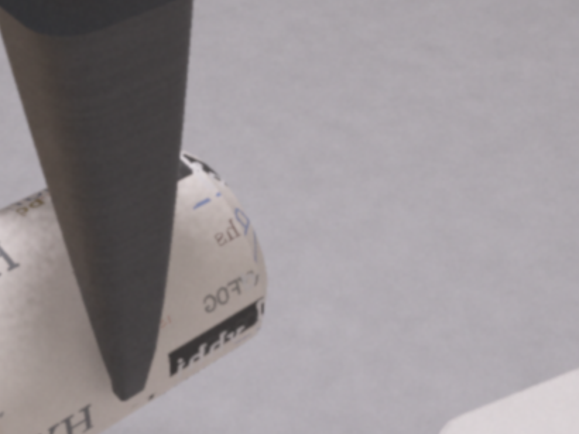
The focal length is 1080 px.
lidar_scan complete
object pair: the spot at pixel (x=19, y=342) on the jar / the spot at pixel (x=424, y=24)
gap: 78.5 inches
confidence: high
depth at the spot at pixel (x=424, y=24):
84.2 inches
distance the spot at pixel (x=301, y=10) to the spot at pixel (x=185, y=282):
78 inches
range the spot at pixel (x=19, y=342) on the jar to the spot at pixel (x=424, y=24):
78.5 inches
